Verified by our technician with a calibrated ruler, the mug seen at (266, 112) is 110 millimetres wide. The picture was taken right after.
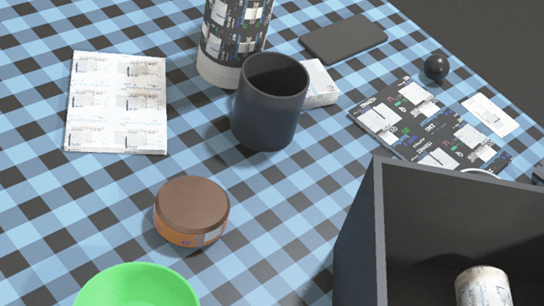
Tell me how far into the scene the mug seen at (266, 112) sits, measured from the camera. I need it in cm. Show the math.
Real size ≈ 11.0 cm (from the question)
Edge pixels: (235, 94), (301, 108)
Size in the image = √((301 - 235)² + (108 - 94)²) = 67 px
Focal length ≈ 700 px
Depth = focal length · real size / size in the image = 700 · 11.0 / 67 = 114.9 cm
